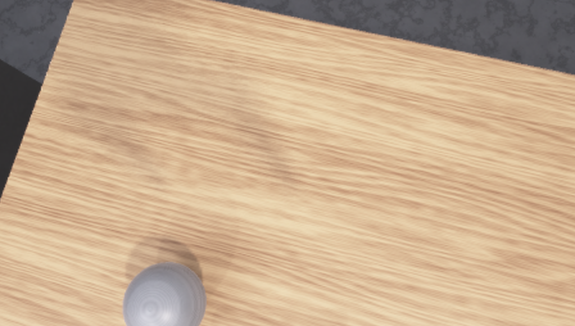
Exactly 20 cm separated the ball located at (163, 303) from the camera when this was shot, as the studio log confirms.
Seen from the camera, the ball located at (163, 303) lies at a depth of 20 cm.
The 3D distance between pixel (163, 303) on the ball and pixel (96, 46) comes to 17.5 cm.
